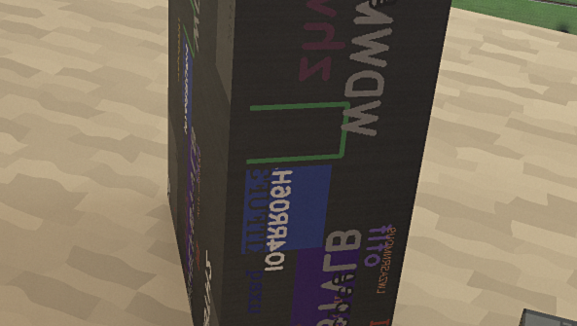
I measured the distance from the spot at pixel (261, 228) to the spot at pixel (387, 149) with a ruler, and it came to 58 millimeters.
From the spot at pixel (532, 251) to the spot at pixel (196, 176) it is 237 millimeters.
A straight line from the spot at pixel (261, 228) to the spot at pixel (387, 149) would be 58 millimeters long.
